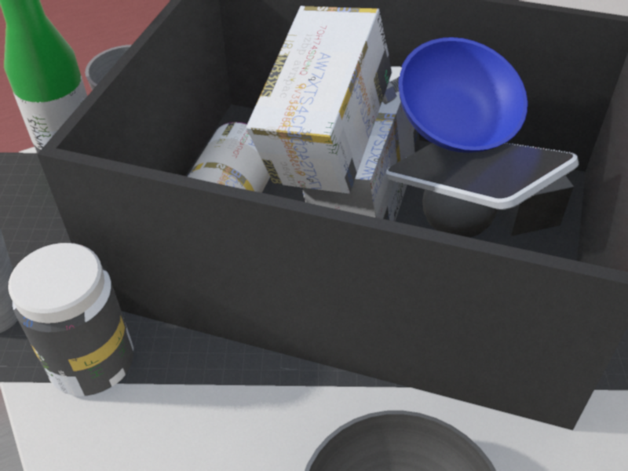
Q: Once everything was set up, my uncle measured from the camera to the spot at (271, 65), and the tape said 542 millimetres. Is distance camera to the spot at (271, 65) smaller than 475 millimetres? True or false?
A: False
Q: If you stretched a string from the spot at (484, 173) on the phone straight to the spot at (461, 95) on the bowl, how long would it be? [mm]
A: 74
